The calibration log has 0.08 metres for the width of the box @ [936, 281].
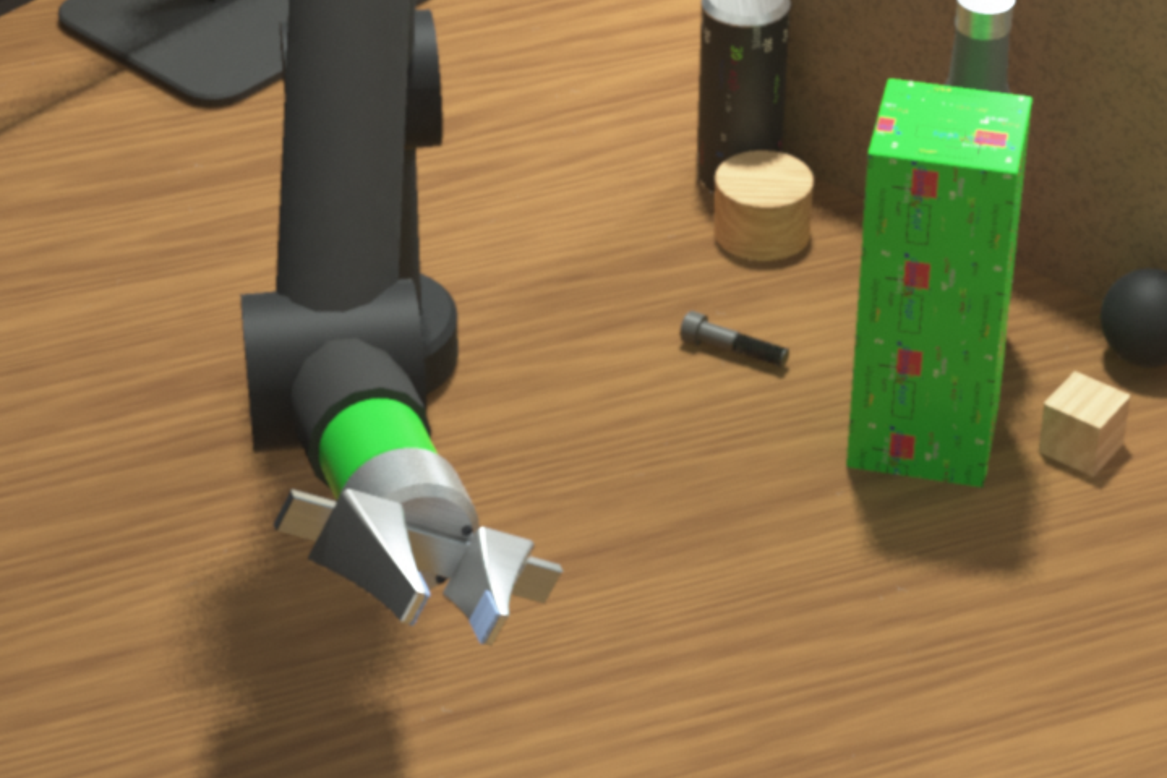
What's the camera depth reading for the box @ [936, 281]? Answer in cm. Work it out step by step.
True size = 8.0 cm (from the question)
Endpoints: (860, 275), (1010, 291)
Size in pixels = sqrt((1010 - 860)^2 + (291 - 275)^2) = 151 px
Focal length ≈ 2950 px
Depth = focal length * true size / size in pixels = 2950 * 8.0 / 151 = 156.3 cm
